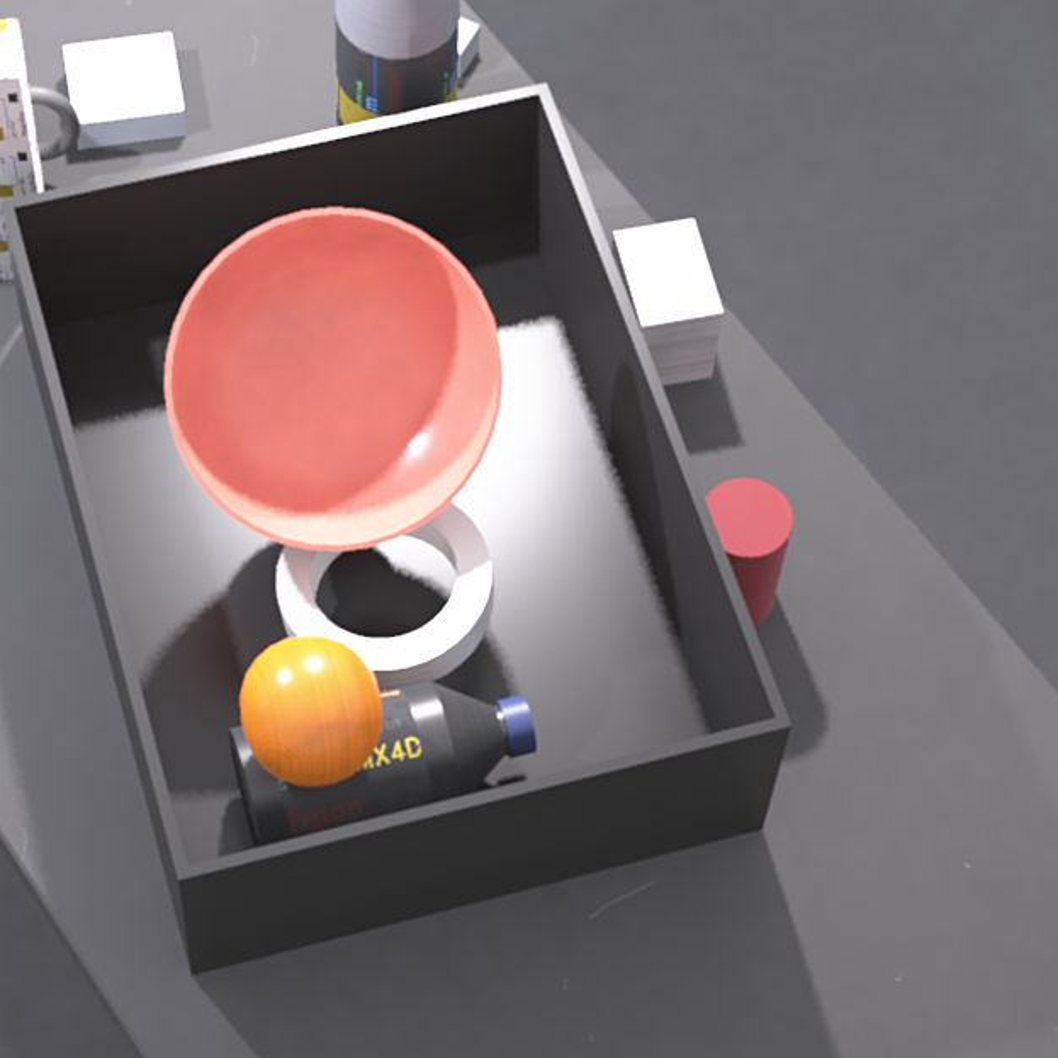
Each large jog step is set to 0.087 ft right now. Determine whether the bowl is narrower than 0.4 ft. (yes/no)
no
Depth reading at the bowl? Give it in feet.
5.1 ft
